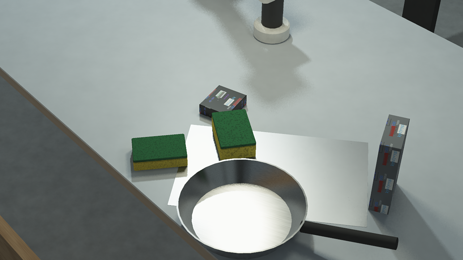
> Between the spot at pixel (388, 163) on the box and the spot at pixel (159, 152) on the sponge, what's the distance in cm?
45 cm.
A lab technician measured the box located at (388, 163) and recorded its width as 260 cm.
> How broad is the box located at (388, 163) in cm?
It looks closer to 4 cm, so I'd double-check that 260 cm.
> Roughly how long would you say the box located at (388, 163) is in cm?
19 cm.
